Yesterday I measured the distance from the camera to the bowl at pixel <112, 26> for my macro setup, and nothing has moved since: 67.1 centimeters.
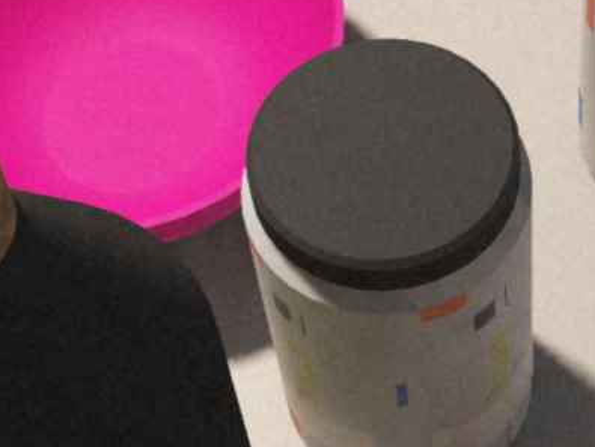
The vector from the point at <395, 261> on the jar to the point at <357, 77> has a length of 5.2 centimeters.
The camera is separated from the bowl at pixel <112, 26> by 67.1 centimeters.
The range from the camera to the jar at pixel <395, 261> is 47.1 centimeters.
